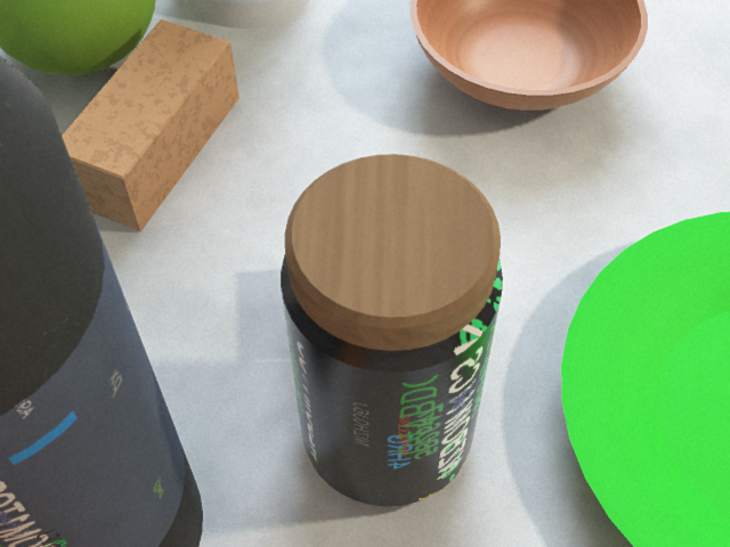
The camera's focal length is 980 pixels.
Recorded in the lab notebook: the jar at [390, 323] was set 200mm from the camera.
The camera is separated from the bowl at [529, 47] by 384mm.
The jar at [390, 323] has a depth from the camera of 200mm.
